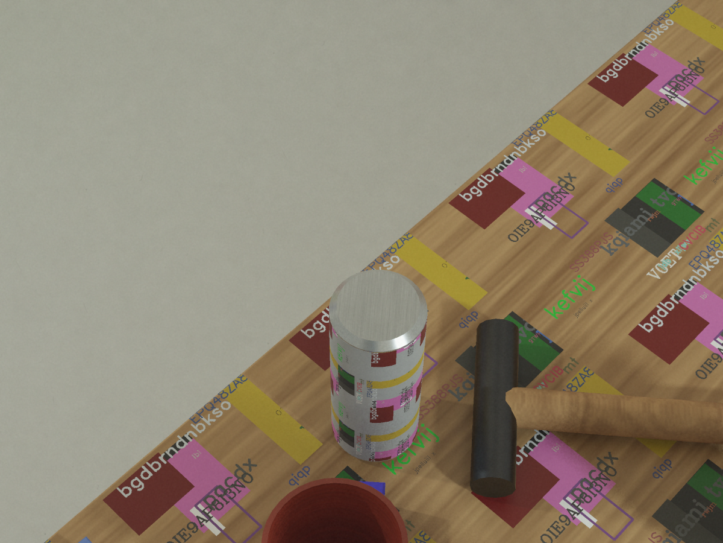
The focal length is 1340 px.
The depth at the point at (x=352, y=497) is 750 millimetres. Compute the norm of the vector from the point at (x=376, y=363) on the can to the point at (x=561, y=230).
269 millimetres
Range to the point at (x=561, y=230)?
985 millimetres
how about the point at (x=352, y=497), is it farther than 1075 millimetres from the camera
No
